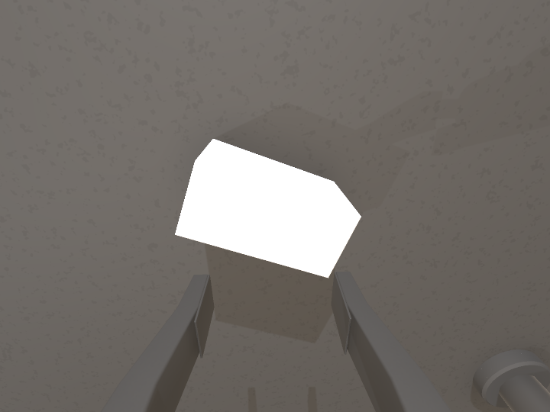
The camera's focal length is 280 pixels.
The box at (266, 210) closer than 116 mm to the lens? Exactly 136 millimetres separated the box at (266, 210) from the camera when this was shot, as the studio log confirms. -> Nope
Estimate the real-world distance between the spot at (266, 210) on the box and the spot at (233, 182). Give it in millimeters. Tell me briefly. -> I get 21 mm.
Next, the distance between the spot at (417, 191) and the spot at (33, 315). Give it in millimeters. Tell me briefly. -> I get 308 mm.
